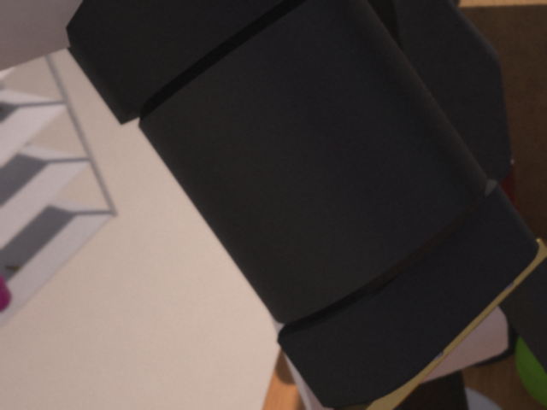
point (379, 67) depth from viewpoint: 11.6 inches
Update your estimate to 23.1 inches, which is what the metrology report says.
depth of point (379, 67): 23.1 inches
